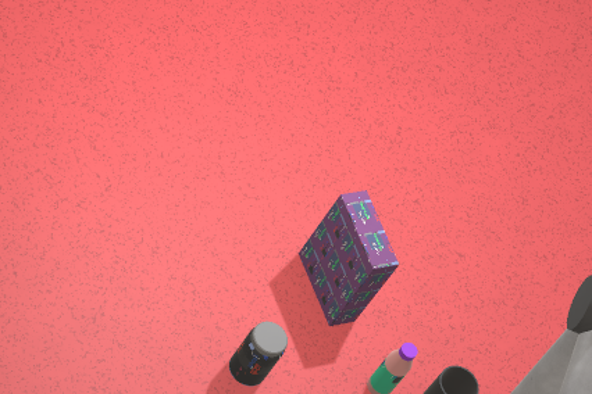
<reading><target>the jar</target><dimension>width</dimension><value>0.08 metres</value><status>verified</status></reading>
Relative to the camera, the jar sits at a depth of 4.98 metres.
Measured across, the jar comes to 0.08 metres.
